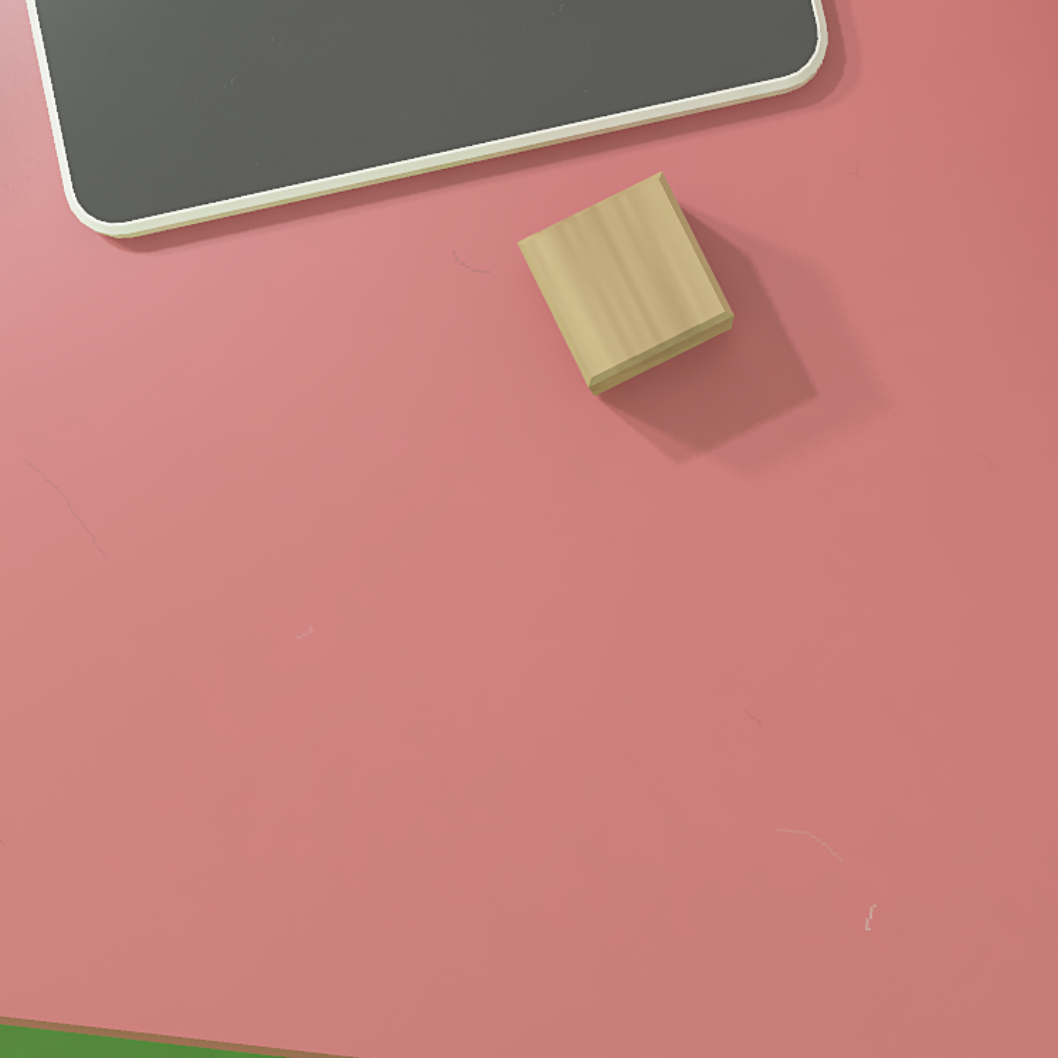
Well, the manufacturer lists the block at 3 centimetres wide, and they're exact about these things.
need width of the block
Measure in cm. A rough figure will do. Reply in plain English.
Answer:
3 centimetres
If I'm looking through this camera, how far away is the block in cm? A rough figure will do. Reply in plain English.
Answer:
The depth is 41 centimetres.
